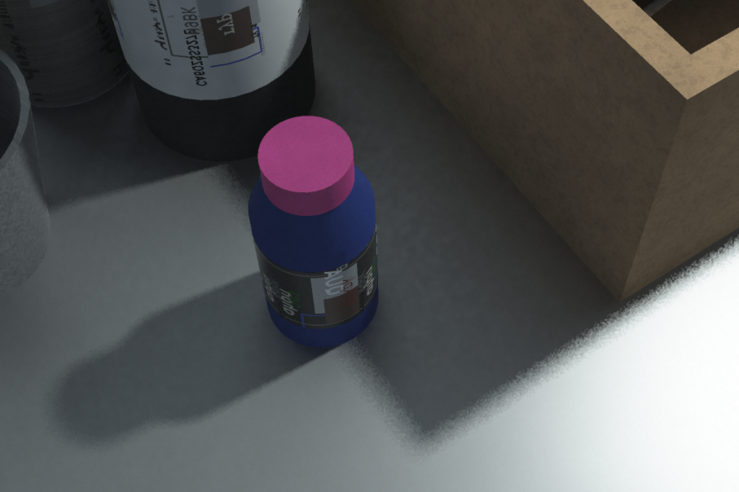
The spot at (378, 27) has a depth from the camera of 19.8 inches.
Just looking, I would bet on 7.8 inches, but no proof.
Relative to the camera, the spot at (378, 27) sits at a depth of 19.8 inches.
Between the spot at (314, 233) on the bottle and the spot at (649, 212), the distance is 4.4 inches.
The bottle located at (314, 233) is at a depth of 14.3 inches.
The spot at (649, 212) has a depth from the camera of 14.8 inches.
